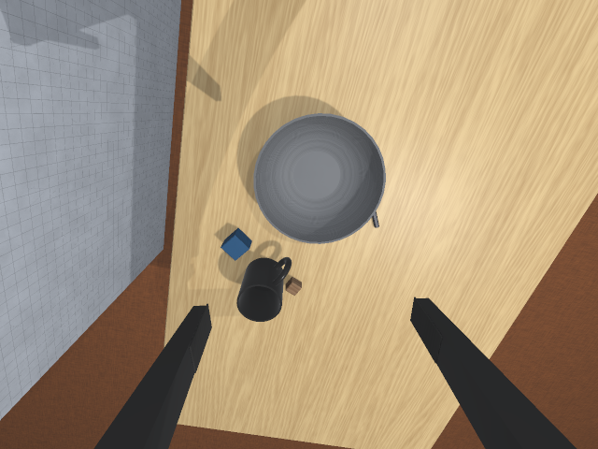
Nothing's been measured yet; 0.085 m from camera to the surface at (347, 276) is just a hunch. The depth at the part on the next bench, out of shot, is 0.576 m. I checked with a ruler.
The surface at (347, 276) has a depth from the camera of 0.504 m.
